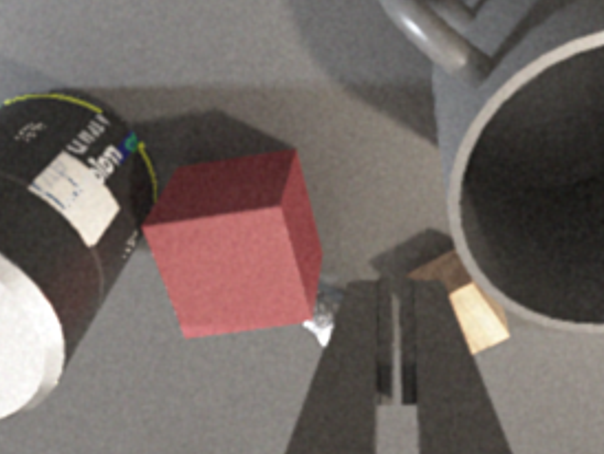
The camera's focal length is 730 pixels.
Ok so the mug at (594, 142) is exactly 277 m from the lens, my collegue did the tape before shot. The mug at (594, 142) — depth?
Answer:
Roughly 277 mm. The 277 m figure must have the wrong number or unit.
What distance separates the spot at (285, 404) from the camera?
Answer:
368 mm.
